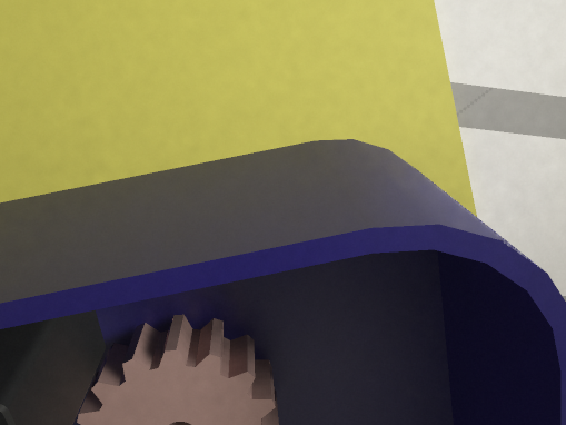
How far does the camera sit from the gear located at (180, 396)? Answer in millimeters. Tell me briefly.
Measured from the camera, the gear located at (180, 396) is 94mm away.
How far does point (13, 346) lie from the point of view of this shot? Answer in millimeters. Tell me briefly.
The distance between the lens and point (13, 346) is 71mm.
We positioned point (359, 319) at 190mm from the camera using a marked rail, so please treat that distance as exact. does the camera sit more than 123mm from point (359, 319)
Yep
